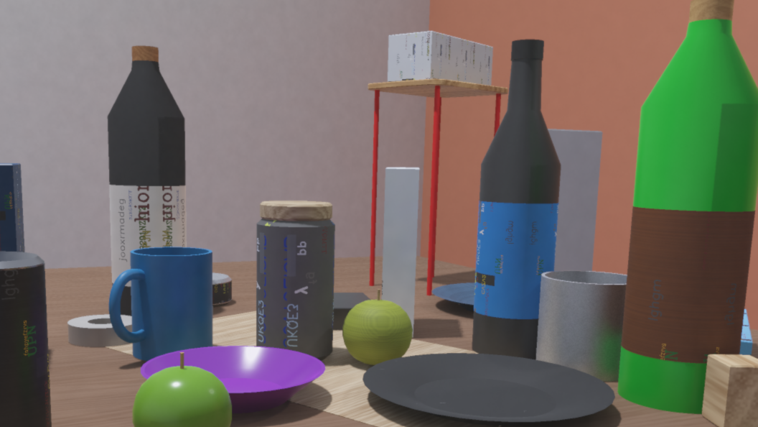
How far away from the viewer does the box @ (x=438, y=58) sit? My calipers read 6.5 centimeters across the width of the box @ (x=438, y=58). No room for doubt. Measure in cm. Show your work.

Actual size = 6.5 cm (as stated)
Edge pixels: (439, 78), (441, 33)
Apparent size = √((441 − 439)² + (78 − 33)²) = 45 px
Focal length ≈ 790 px
Distance from the camera = focal length × actual size / apparent size = 790 × 6.5 / 45 = 114.1 cm
